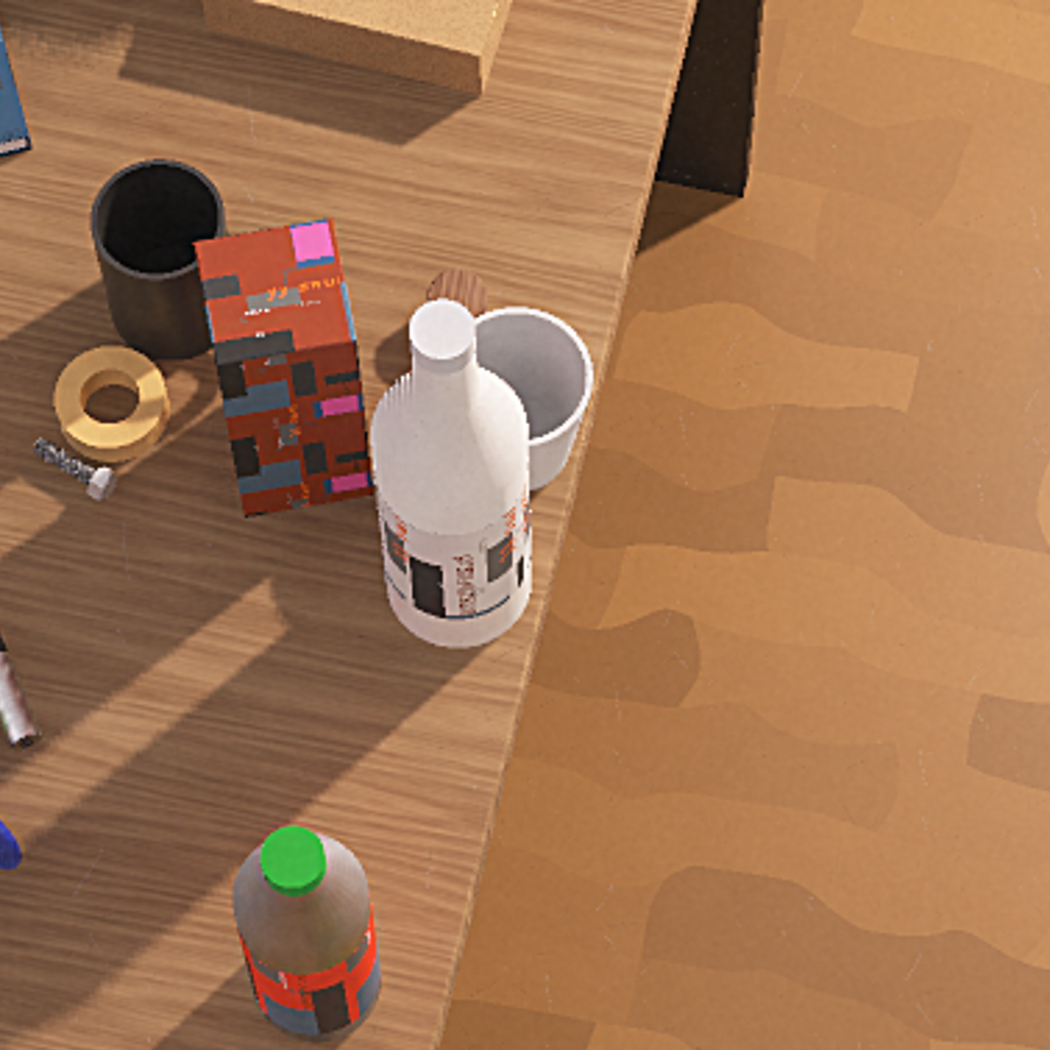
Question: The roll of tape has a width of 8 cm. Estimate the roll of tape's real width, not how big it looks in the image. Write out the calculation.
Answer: Physical span ≈ 8.0 cm (from the question)
No estimate is needed, so the answer is 8.0 cm.
